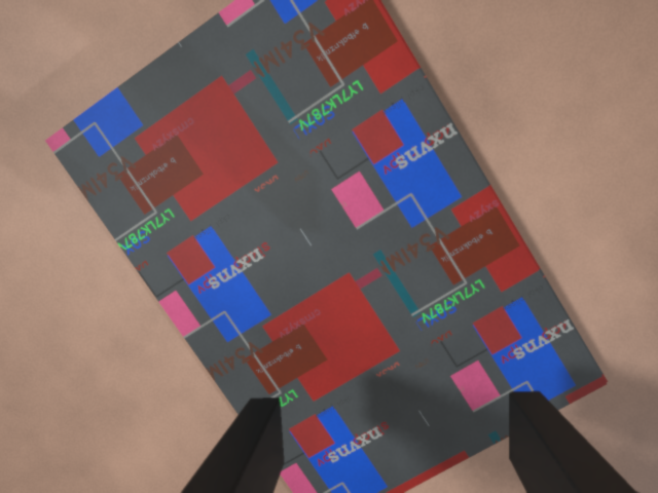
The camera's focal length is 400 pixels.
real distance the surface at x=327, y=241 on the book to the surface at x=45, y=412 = 15.1 cm
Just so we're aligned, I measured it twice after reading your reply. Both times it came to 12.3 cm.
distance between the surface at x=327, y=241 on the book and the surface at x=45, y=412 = 12.3 cm
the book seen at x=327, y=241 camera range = 12.3 cm
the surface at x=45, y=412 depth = 15.5 cm
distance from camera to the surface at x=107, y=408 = 15.1 cm
